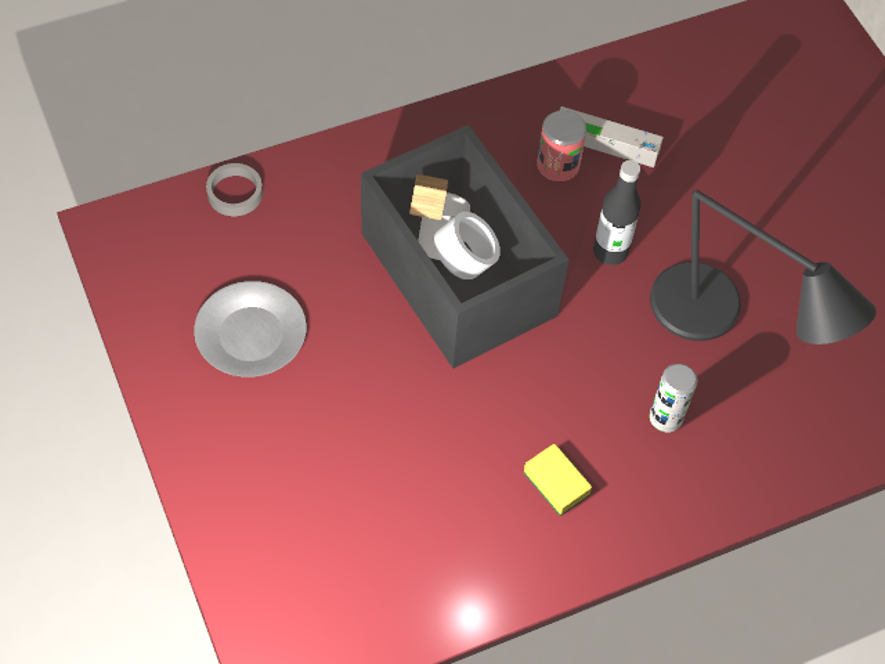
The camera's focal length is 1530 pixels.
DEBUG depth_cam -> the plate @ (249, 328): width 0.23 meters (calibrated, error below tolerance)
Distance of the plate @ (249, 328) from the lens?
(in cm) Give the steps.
Real span = 23.0 cm (from the question)
Opposite edges: (194, 329), (304, 329)
Span in pixels = 304 - 194 = 110 px
Distance = focal length · real span / span in pixels = 1530 · 23.0 / 110 = 319.9 cm
